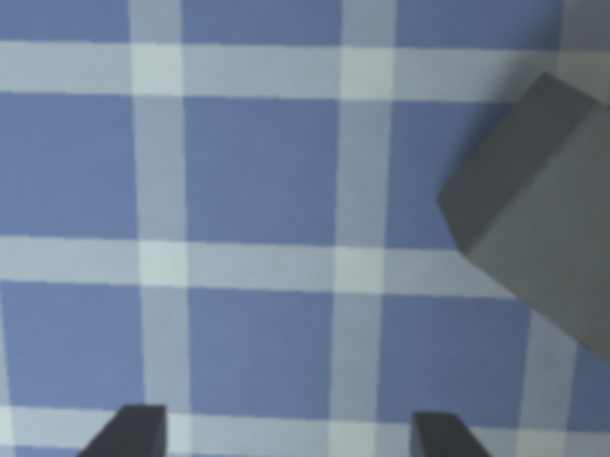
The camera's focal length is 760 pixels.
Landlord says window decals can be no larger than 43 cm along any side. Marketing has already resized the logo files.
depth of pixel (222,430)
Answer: 22.6 cm.
